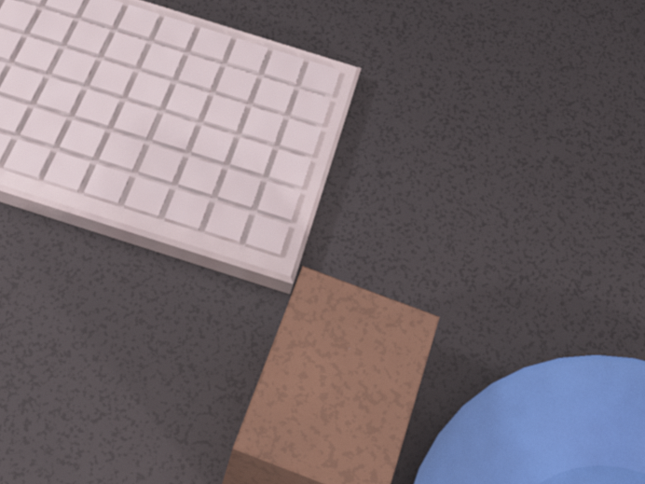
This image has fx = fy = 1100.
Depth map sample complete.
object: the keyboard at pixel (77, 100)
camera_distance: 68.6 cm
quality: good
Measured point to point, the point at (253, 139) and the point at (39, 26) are 16 cm apart.
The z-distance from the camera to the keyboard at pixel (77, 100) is 68.6 cm.
